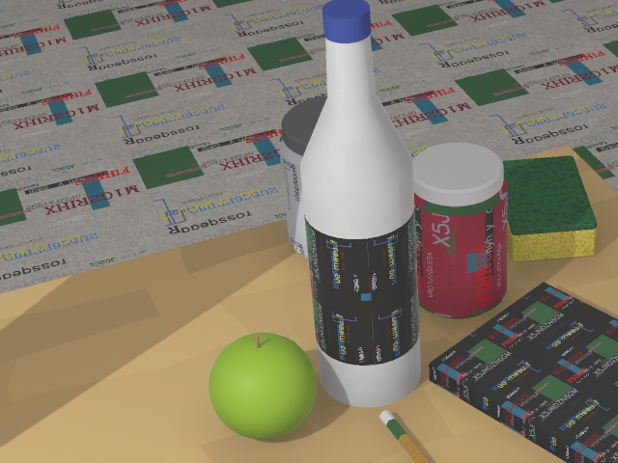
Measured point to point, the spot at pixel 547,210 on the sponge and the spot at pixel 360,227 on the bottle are 11 inches apart.
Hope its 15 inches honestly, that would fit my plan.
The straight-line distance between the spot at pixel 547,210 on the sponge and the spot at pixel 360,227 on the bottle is 11 inches.
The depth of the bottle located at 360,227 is 37 inches.
